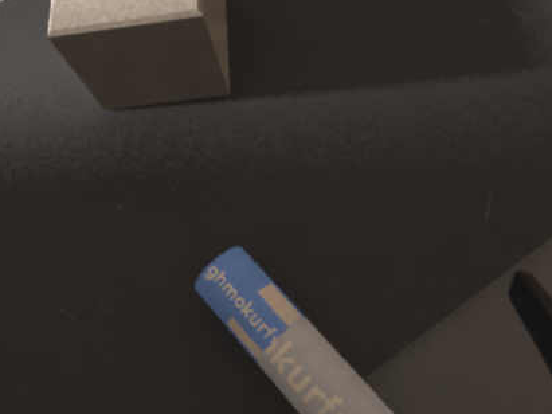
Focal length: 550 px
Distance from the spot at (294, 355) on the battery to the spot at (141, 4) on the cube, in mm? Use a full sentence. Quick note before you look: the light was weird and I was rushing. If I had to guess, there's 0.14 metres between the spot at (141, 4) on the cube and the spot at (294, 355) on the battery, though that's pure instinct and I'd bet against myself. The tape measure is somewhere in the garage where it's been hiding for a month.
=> Between the spot at (141, 4) on the cube and the spot at (294, 355) on the battery, the distance is 121 mm.
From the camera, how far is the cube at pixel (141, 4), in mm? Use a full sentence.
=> Seen from the camera, the cube at pixel (141, 4) lies at a depth of 175 mm.
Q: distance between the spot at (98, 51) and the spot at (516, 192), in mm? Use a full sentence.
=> The spot at (98, 51) and the spot at (516, 192) are 154 mm apart.
